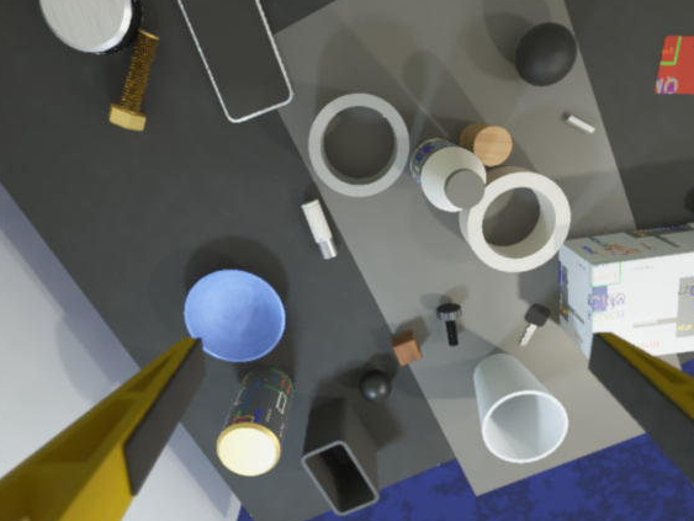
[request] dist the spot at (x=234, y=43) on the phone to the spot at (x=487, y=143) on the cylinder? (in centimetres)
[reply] 26.7 cm.
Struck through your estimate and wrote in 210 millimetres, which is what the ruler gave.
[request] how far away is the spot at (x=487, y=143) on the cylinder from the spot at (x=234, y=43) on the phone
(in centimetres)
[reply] 21 cm.
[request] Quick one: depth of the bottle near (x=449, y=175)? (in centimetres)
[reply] 31.2 cm.
